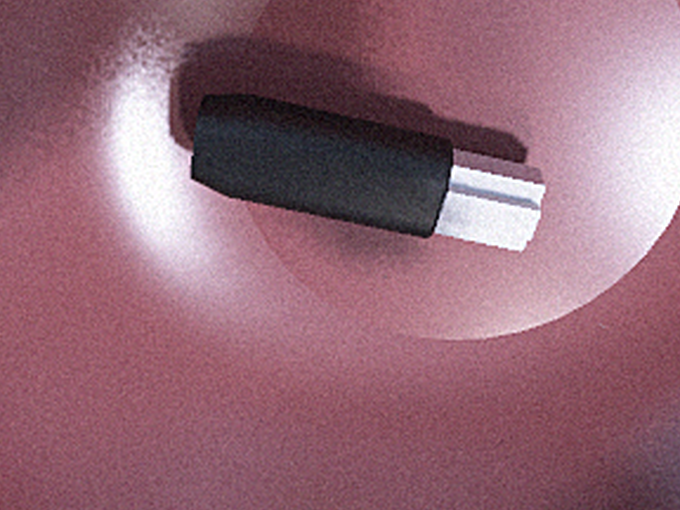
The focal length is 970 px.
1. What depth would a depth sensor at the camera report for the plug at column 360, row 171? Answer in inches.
5.7 in
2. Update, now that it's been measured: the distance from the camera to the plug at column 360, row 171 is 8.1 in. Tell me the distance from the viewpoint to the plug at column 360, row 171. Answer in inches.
8.1 in
